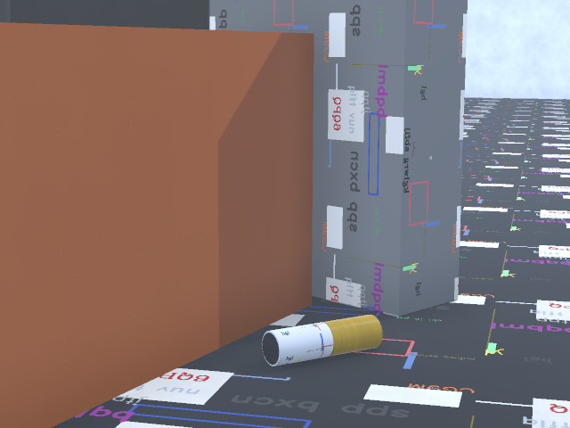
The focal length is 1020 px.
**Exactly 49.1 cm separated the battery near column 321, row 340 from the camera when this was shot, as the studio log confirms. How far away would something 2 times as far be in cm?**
98.2 cm

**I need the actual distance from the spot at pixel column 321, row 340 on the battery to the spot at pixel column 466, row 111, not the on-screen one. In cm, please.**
around 208.2 cm

